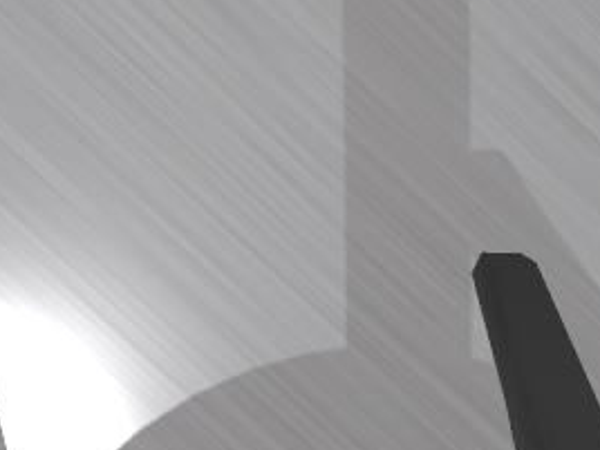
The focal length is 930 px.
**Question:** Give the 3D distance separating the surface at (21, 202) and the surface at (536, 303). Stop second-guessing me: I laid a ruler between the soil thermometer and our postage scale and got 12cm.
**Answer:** 6.8cm.

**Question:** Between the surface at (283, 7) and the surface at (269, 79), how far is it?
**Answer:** 1cm.

